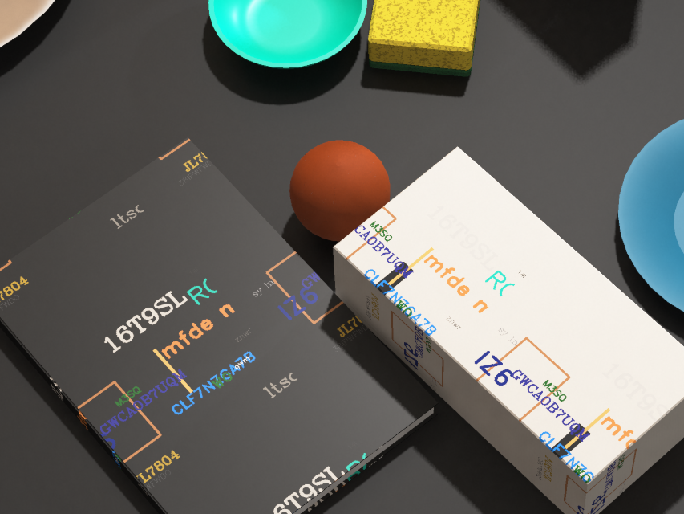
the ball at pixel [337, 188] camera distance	1.35 meters
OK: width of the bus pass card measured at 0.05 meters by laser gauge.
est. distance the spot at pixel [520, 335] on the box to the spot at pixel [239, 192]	0.2 meters
